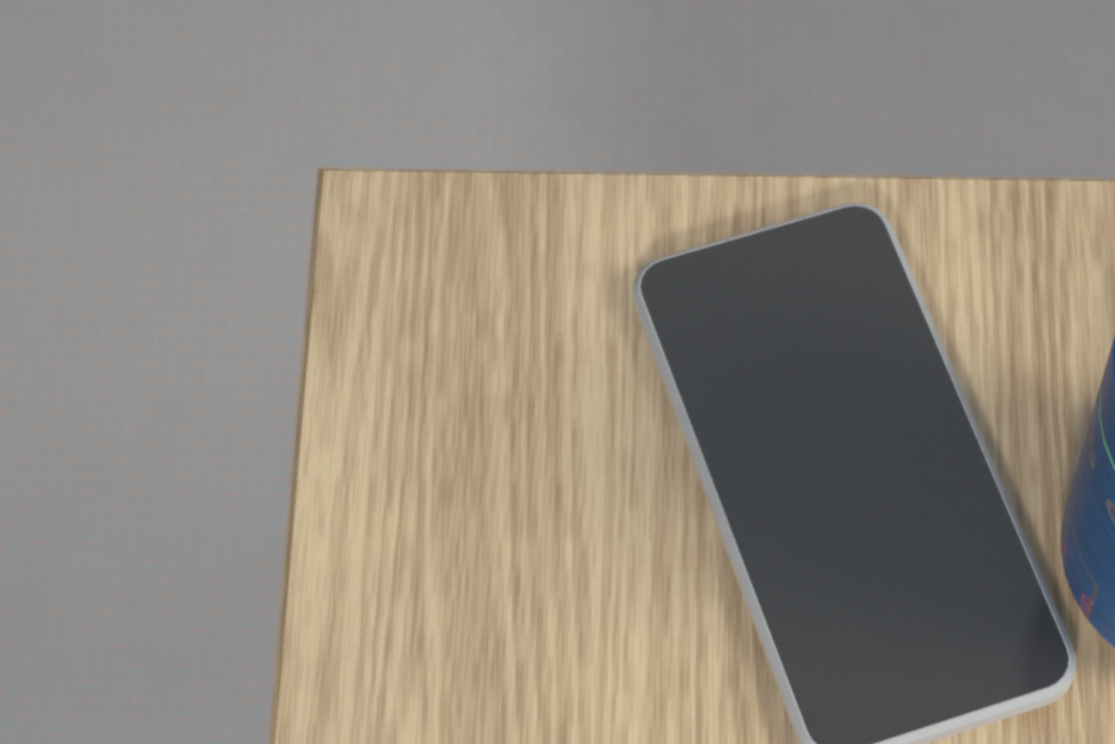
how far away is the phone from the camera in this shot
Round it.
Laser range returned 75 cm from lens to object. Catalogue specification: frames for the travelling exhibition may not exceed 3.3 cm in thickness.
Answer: 75 cm
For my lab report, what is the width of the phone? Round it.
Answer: approx. 8 cm
